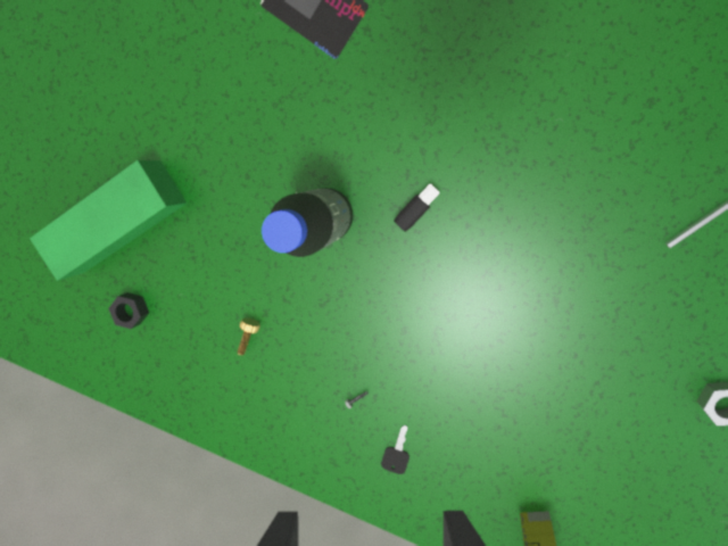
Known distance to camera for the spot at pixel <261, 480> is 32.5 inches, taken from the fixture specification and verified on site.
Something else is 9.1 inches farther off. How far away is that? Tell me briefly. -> It works out to 41.6 inches.
